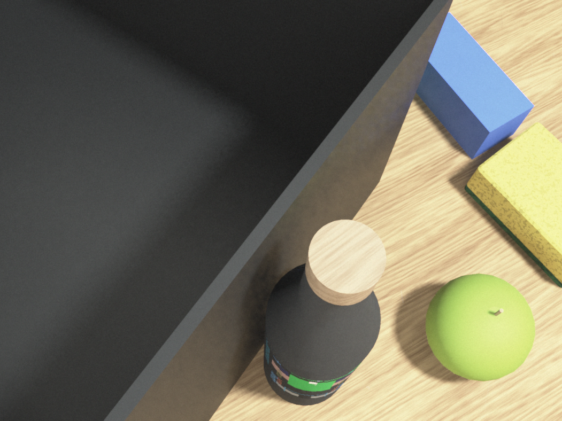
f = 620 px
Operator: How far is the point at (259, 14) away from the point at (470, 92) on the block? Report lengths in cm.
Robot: 19
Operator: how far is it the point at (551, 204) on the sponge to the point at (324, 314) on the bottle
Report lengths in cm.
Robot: 28
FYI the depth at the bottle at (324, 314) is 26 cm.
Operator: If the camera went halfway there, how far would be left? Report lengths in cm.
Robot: 13
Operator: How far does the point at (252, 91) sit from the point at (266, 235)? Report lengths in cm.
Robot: 27
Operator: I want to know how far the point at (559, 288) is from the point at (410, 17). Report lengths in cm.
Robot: 26
